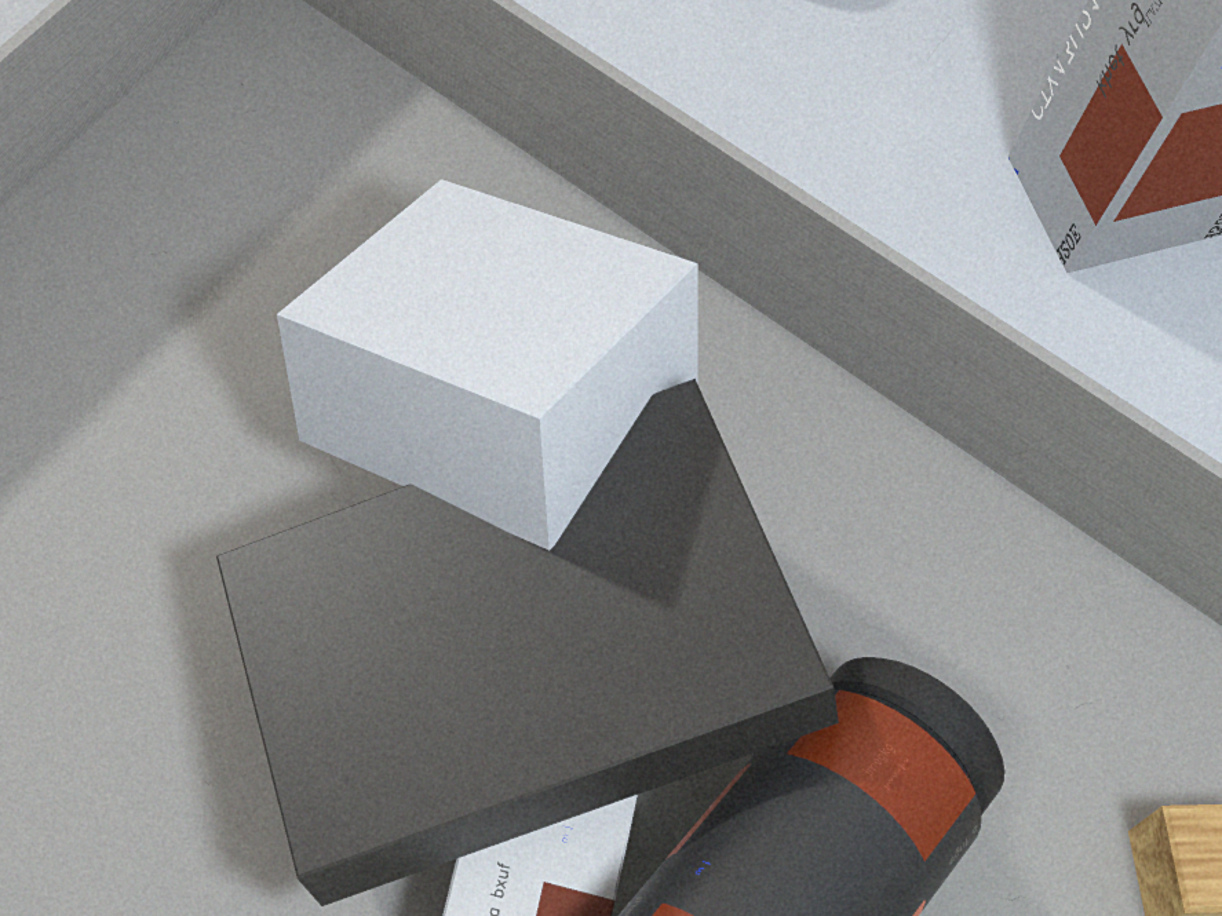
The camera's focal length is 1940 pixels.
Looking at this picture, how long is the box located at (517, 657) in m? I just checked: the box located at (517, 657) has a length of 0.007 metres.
That 0.007 metres doesn't fit this picture. I'd estimate 0.158 metres.
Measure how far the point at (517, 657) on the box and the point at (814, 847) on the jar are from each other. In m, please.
0.098 metres
